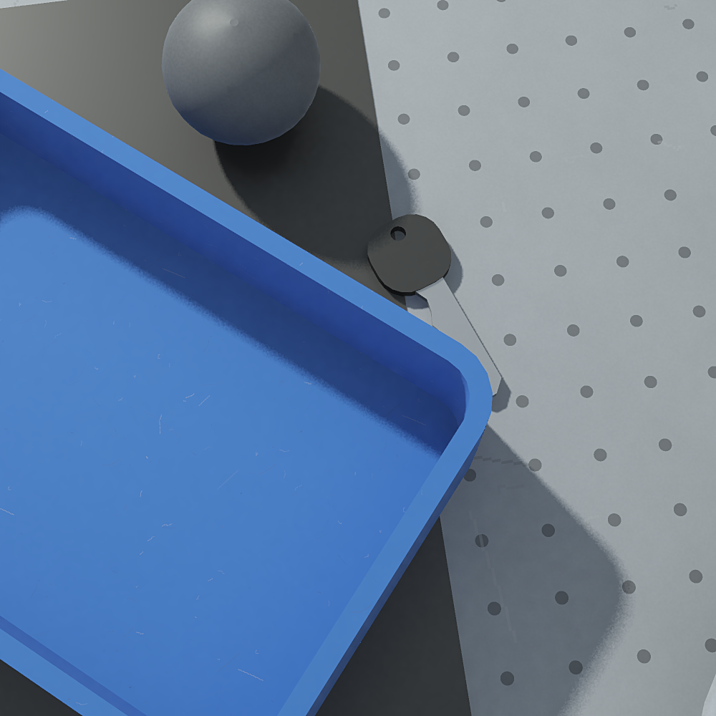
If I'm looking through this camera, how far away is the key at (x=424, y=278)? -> 12.8 in.
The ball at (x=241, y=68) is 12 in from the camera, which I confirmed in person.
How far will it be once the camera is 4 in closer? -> 8 in.
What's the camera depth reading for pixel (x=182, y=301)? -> 12.7 in.
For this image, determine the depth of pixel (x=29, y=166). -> 13.2 in.
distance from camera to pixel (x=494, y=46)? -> 13.7 in.
